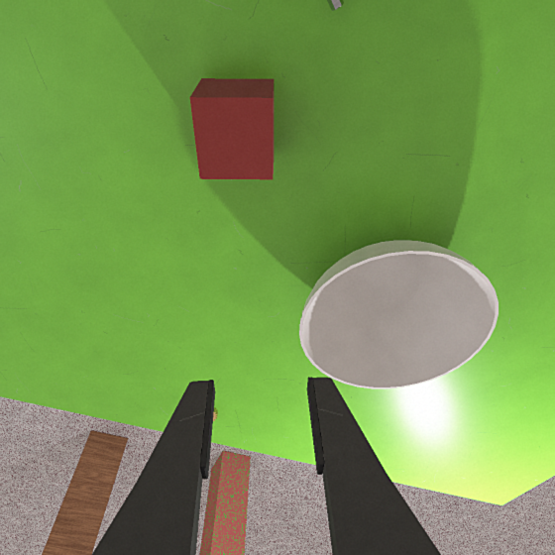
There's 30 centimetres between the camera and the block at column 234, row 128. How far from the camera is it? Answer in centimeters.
30

